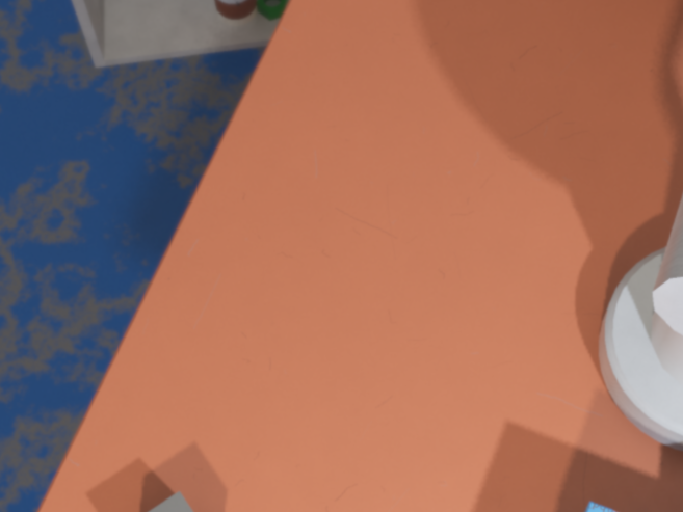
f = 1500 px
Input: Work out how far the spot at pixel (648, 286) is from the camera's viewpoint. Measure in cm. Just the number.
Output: 85.4
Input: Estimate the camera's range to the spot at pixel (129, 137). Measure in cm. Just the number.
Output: 193.9
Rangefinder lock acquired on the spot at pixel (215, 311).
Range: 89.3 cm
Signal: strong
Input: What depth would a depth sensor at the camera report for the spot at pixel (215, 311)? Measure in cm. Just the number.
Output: 89.3
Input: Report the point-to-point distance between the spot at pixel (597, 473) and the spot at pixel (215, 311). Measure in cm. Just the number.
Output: 24.2
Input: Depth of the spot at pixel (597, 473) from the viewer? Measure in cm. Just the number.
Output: 84.8
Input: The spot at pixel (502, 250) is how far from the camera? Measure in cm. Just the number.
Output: 90.3
